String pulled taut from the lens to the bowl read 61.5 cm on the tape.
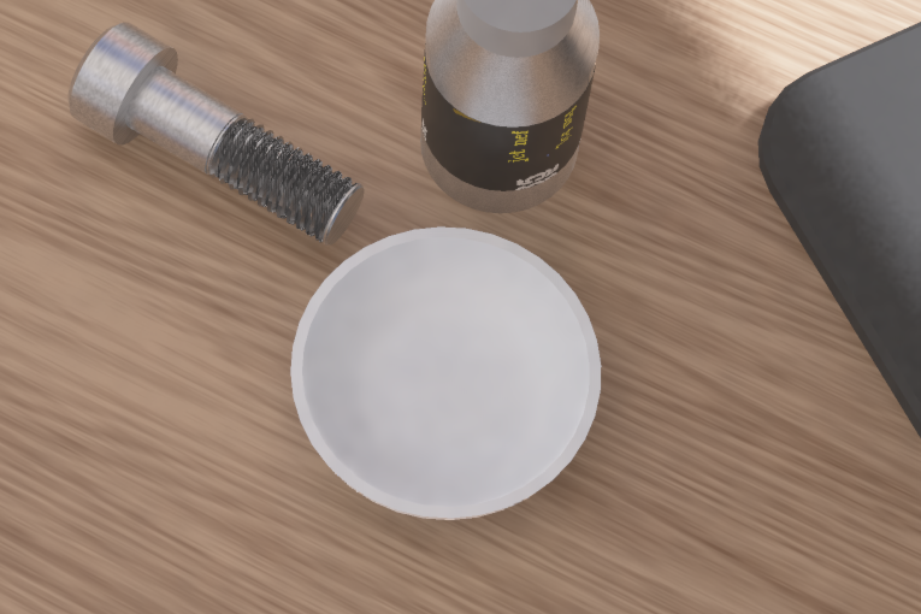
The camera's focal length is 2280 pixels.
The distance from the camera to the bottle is 57.1 cm.
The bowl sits 61.5 cm from the camera.
